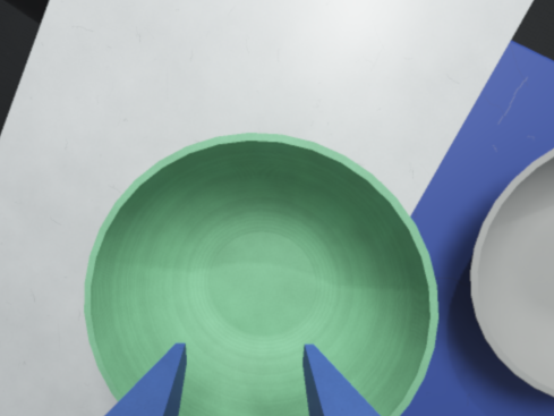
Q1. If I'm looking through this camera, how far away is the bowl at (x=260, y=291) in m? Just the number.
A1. 0.2

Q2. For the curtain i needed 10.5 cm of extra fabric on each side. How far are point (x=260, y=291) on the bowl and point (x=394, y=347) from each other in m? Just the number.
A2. 0.074

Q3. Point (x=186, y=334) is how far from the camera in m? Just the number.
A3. 0.193

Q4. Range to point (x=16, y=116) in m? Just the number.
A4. 0.205

